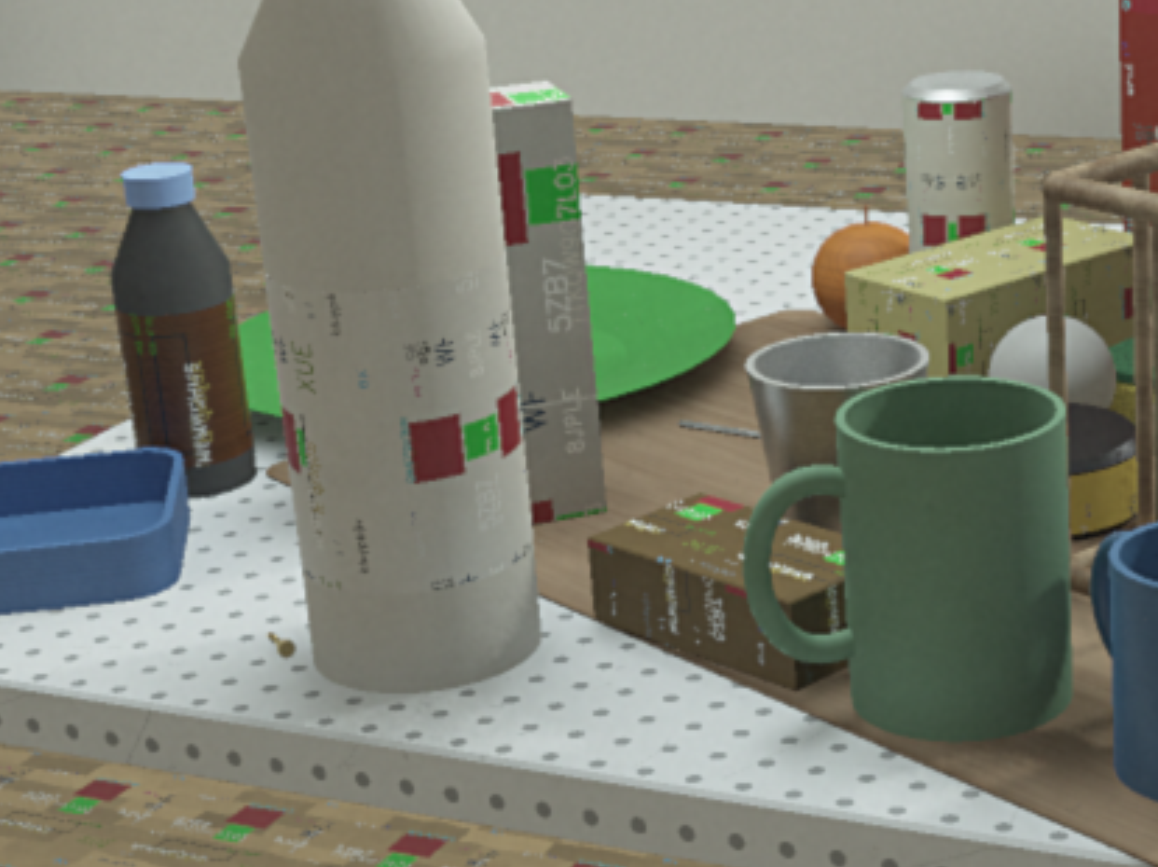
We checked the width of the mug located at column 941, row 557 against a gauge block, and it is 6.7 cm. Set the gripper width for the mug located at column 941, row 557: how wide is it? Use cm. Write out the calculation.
Actual size ≈ 6.7 cm, as given
There's nothing to calculate: the width is 6.7 cm.
